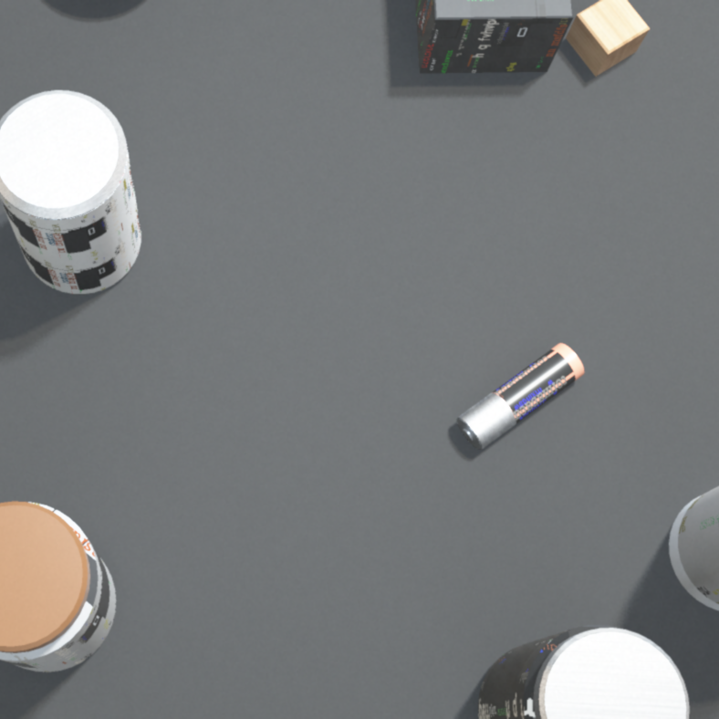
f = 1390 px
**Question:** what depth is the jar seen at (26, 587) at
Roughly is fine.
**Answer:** 59cm

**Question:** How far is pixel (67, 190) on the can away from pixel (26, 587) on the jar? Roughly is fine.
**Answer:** 19cm

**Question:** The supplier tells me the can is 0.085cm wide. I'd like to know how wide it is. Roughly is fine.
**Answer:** Roughly 6cm. The 0.085cm figure must have the wrong number or unit.

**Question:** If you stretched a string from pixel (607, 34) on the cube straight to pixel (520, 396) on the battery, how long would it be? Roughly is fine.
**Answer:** 21cm

